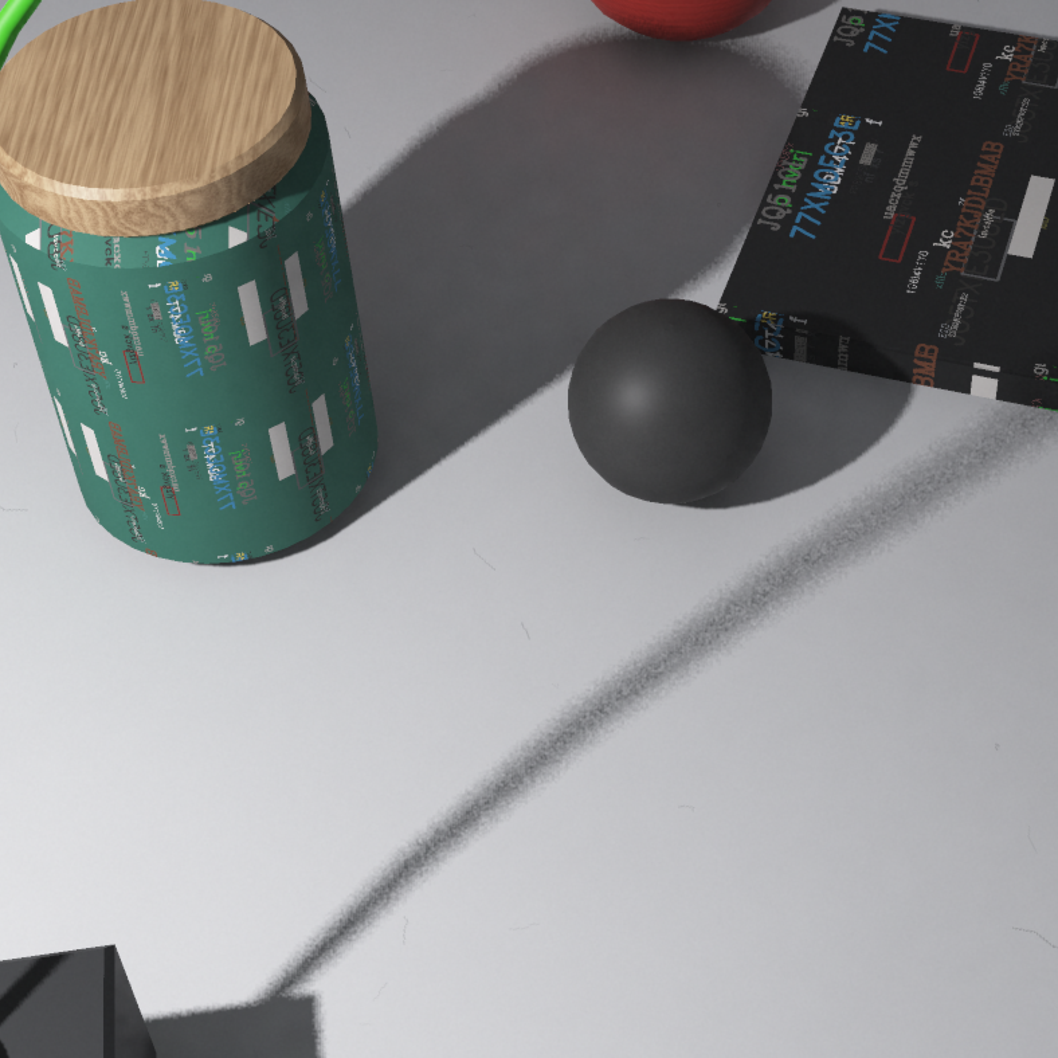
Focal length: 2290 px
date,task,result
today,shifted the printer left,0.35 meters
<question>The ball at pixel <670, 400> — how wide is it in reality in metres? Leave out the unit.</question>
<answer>0.055</answer>
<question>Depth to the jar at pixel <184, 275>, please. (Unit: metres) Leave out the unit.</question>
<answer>0.553</answer>
